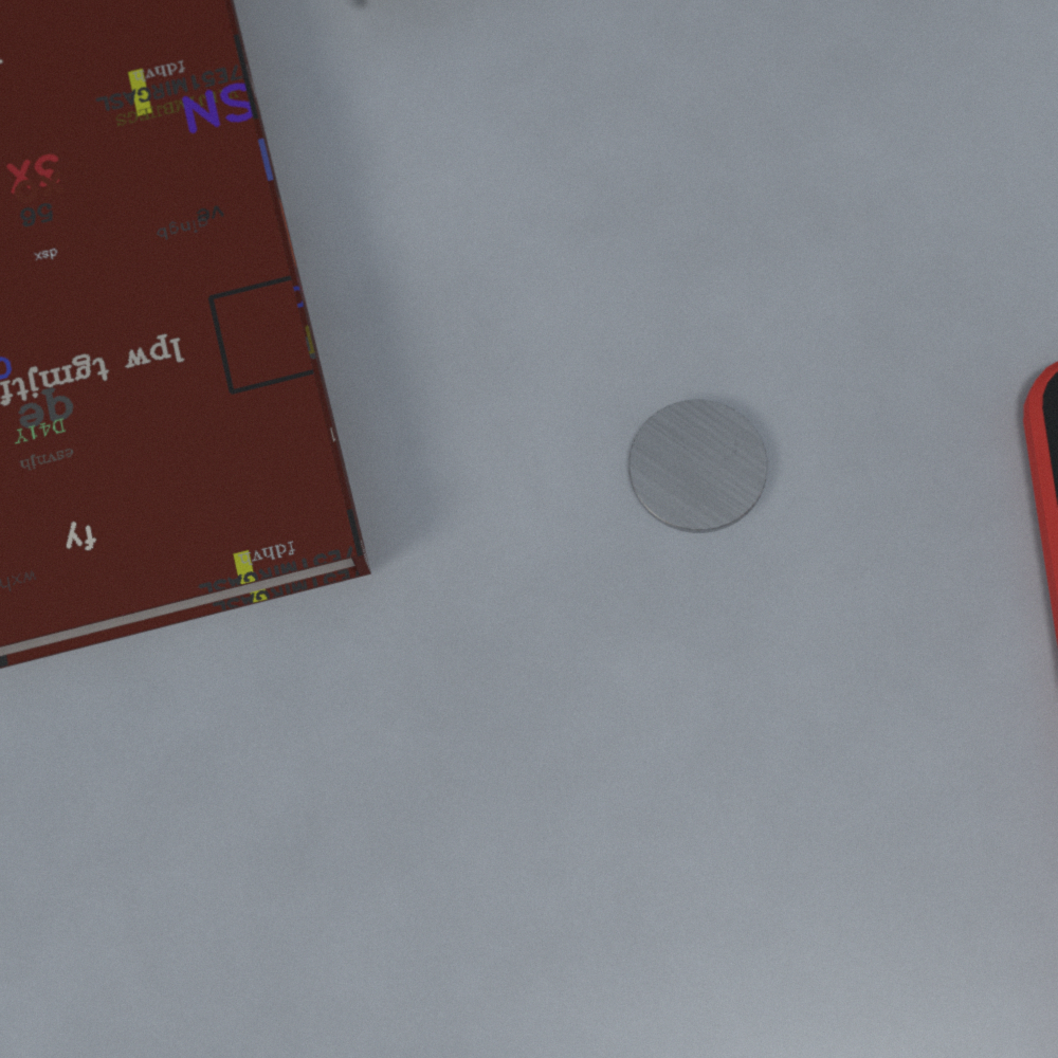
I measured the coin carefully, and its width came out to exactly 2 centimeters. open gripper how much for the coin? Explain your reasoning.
Physical size: about 2.0 cm (from the question)
Answer: 2.0 cm
